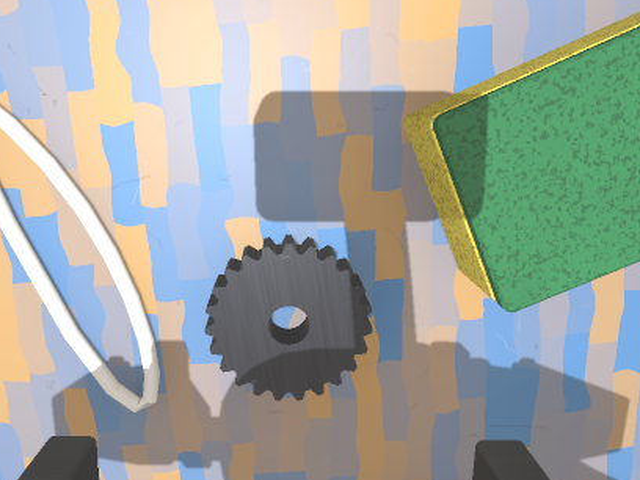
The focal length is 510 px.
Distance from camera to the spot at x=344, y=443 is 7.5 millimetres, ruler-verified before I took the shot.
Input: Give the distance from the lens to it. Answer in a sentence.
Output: About 196 millimetres, going by the photo. Is 7.5 millimetres a typo?
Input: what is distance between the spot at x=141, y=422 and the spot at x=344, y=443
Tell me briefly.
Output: Just about 77 millimetres.
